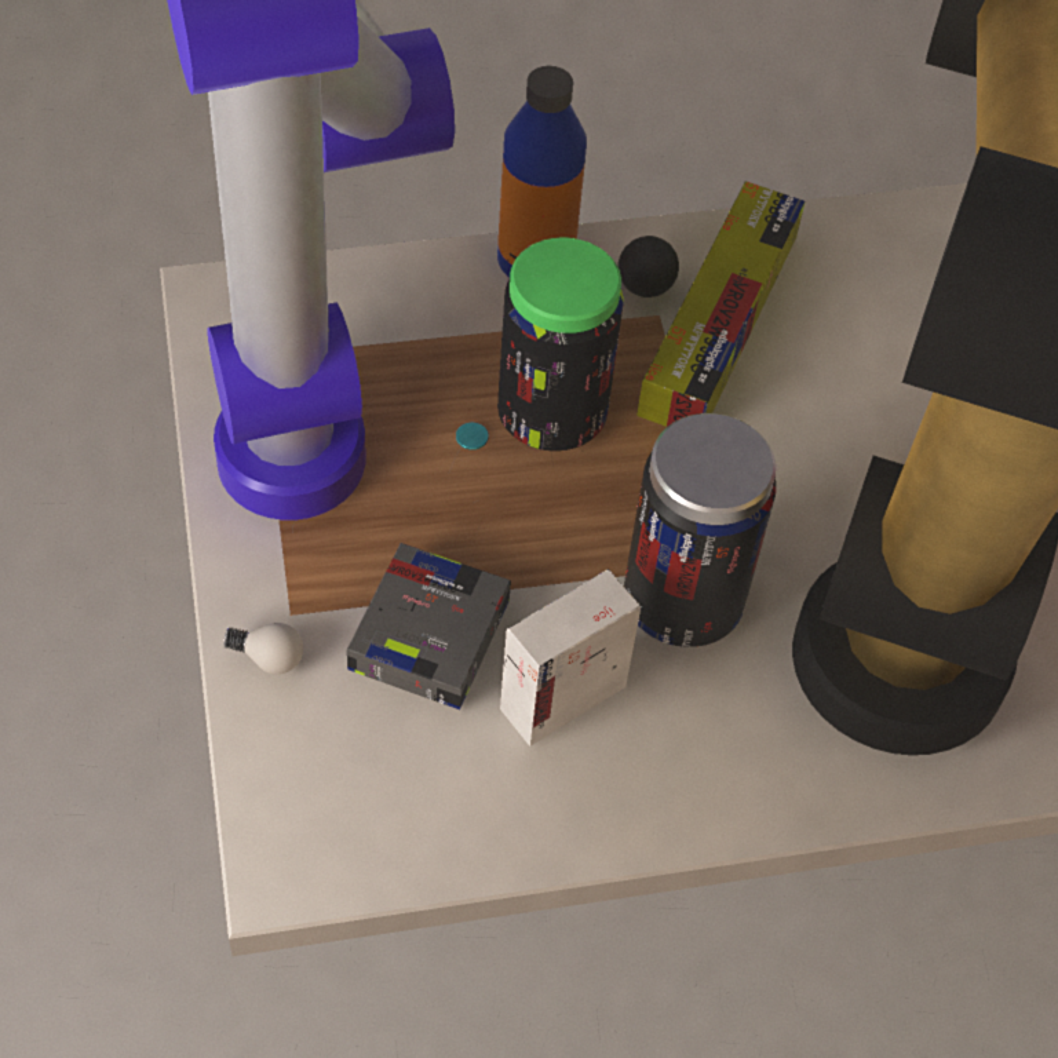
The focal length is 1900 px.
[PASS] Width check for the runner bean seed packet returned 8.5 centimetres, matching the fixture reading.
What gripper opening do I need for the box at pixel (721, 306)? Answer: 5 centimetres
